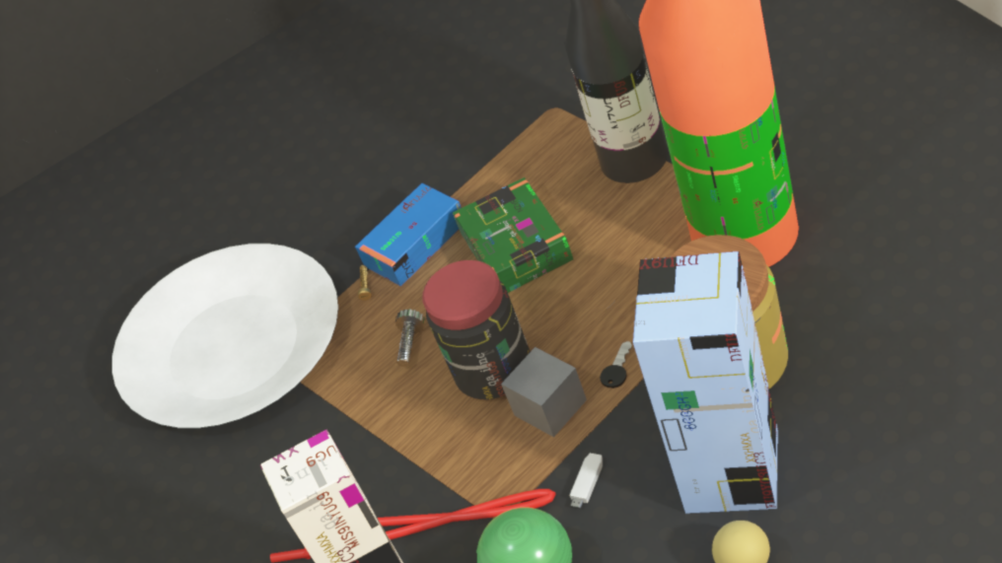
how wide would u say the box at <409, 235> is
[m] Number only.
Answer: 0.05
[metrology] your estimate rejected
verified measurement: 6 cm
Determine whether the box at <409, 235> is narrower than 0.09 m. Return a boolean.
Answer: true
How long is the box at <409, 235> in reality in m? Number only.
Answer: 0.11
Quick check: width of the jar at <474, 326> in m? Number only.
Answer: 0.07
